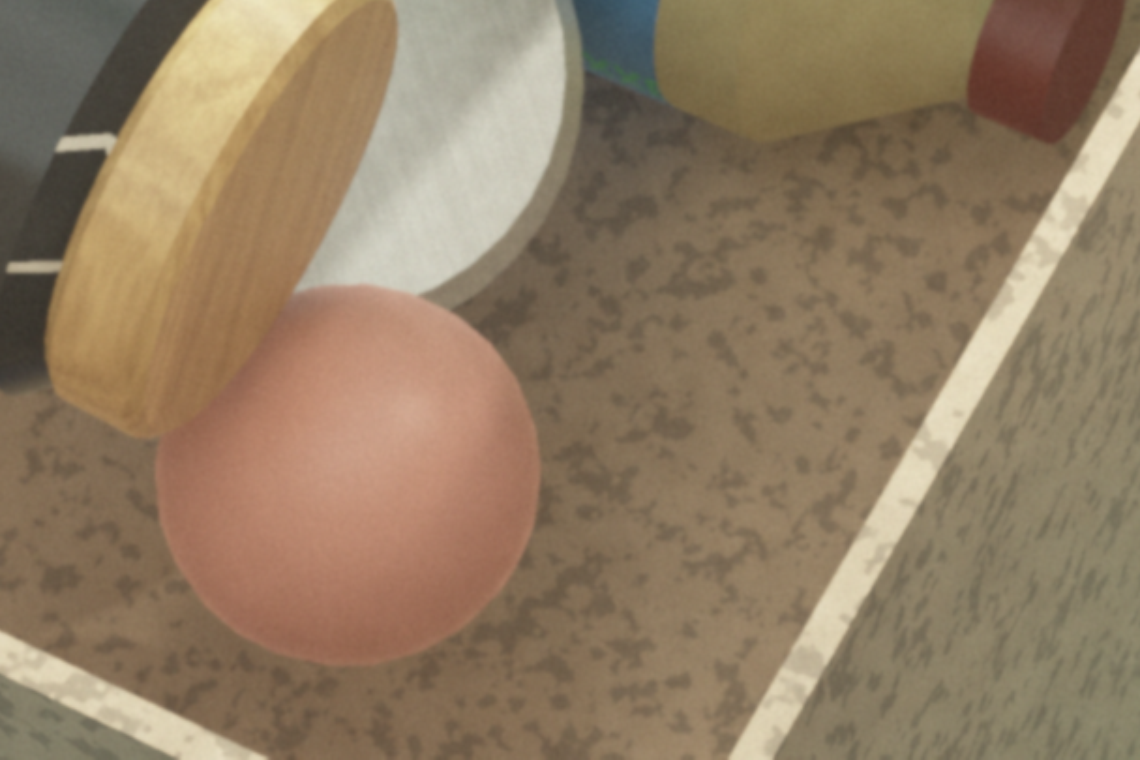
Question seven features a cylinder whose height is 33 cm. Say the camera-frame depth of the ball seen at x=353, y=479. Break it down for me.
Physical size ≈ 5.2 cm
Edge pixels: (227, 623), (488, 343)
Size in pixels = √((488 − 227)² + (623 − 343)²) = 383 px
Focal length ≈ 5040 px
Distance = focal length × physical size ÷ size in pixels = 5040 × 5.2 ÷ 383 = 68.4 cm
